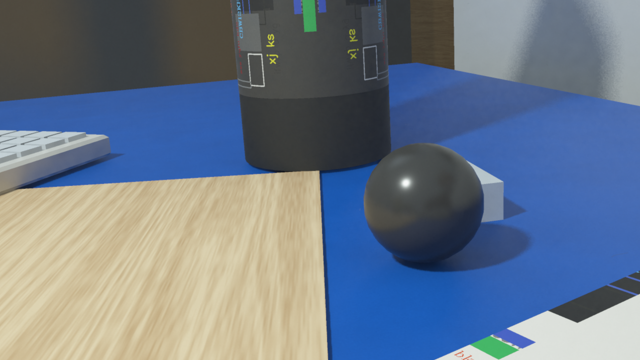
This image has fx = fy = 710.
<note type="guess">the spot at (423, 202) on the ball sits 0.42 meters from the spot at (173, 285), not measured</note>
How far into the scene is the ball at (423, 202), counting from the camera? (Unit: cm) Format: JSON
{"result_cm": 23.2}
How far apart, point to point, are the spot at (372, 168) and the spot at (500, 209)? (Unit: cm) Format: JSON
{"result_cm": 11}
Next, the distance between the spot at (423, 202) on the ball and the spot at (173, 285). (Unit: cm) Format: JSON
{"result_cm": 9}
